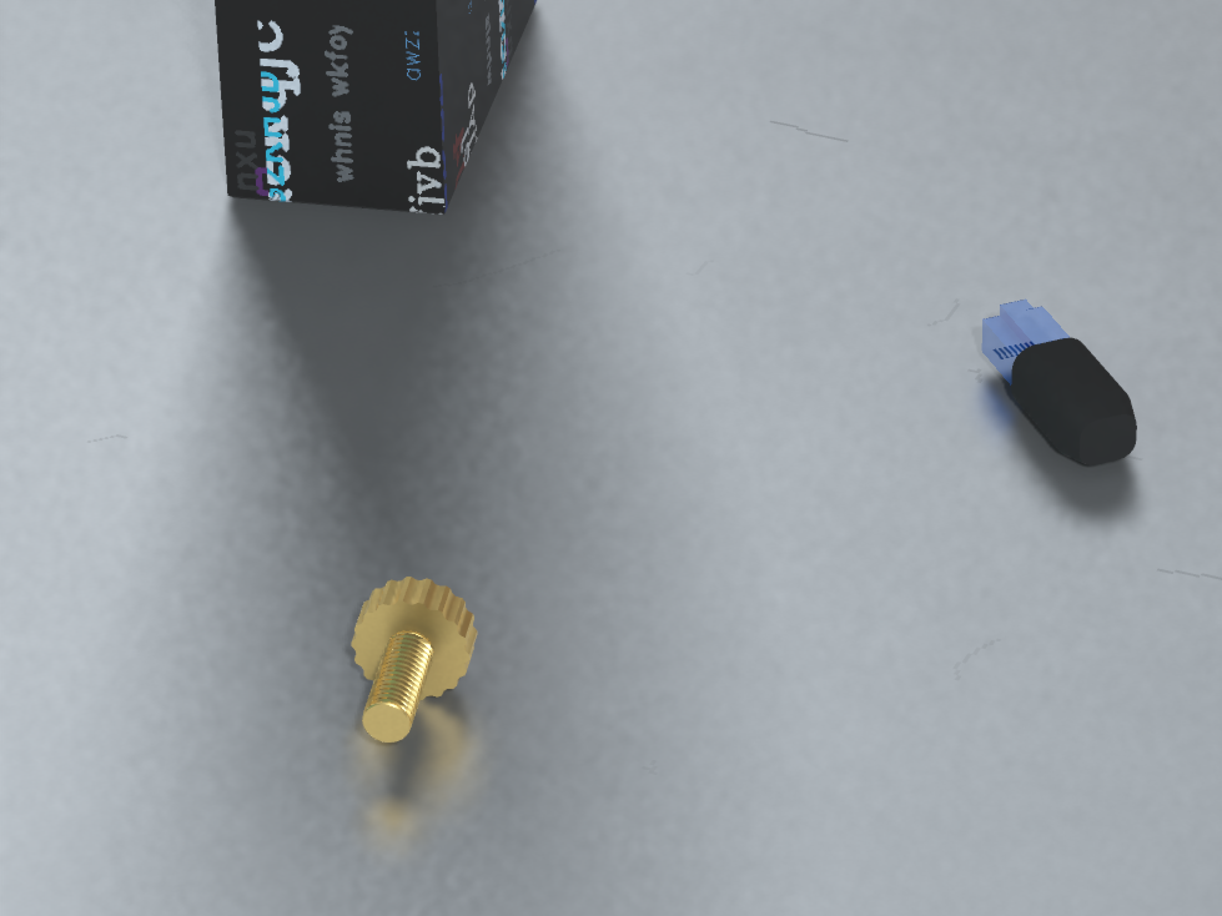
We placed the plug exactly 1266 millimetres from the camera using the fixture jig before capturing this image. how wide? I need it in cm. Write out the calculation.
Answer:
Depth ≈ 126.6 cm, as given
Opposite edges: (1026, 412), (1092, 355)
Size in the image = √((1092 - 1026)² + (412 - 355)²) = 87 px
Focal length ≈ 5580 px
True size = depth × size in the image / focal length = 126.6 × 87 / 5580 = 2.0 cm
